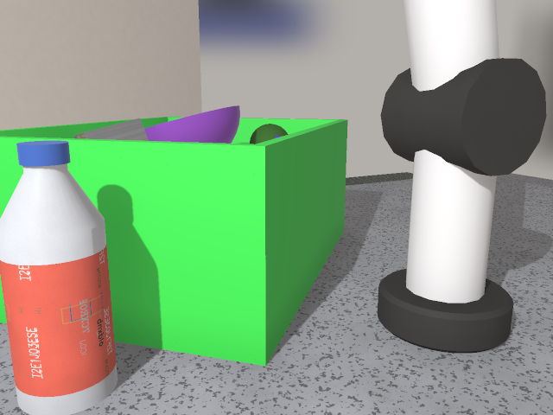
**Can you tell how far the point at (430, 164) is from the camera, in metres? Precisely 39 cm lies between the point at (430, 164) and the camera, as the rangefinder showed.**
0.39

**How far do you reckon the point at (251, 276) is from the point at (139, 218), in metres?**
0.099

